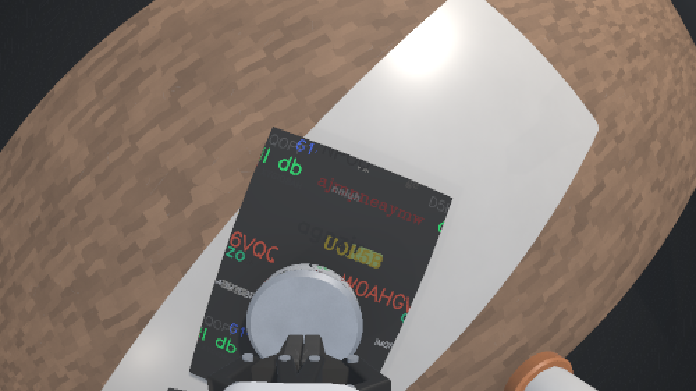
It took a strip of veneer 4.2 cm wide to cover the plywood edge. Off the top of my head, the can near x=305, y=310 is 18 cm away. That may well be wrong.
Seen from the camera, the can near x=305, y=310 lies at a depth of 20 cm.
